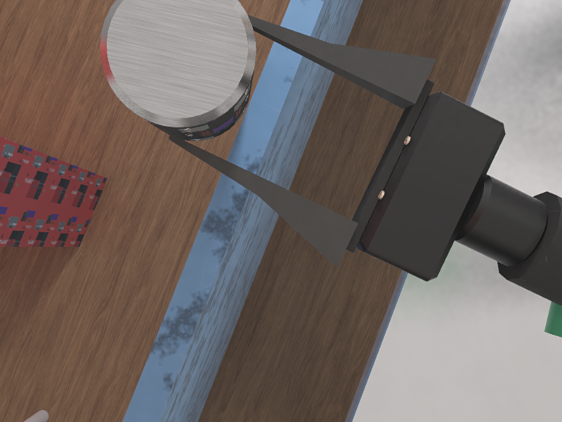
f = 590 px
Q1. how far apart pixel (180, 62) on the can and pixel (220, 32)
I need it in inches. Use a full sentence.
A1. The straight-line distance between pixel (180, 62) on the can and pixel (220, 32) is 0.9 inches.

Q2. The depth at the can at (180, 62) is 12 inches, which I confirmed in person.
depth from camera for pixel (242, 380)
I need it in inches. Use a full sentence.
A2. The scene depth at pixel (242, 380) is 56.6 inches.

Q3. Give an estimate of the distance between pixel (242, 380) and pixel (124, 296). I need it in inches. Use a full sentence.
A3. A string stretched from pixel (242, 380) to pixel (124, 296) would measure 13.9 inches.

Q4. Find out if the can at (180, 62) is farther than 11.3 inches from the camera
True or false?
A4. True.

